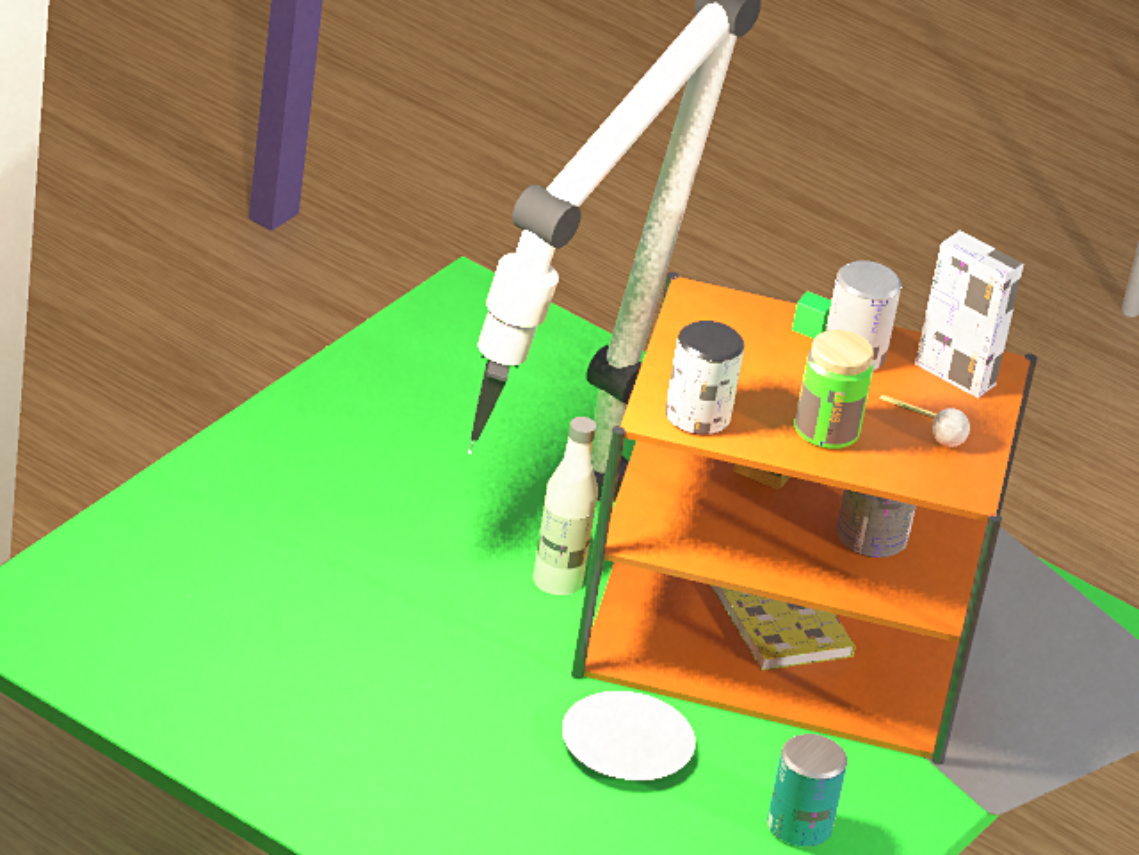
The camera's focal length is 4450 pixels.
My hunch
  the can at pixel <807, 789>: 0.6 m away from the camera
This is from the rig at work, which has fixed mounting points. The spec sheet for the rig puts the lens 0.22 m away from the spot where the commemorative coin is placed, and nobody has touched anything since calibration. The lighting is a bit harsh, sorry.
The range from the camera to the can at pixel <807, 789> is 4.9 m.
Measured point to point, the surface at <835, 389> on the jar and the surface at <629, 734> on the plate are 0.5 m apart.
